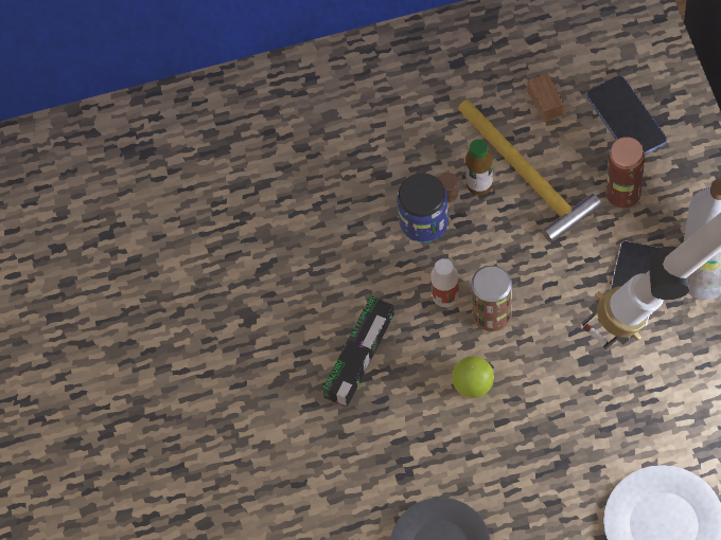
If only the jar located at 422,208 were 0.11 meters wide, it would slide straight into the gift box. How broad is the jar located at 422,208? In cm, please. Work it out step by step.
Depth ≈ 358.1 cm
Edges: (397, 209), (446, 205)
Size in the image = √((446 - 397)² + (209 - 205)²) = 49 px
Focal length ≈ 2140 px
Physical size = depth · size in the image / focal length = 358.1 · 49 / 2140 = 8.2 cm
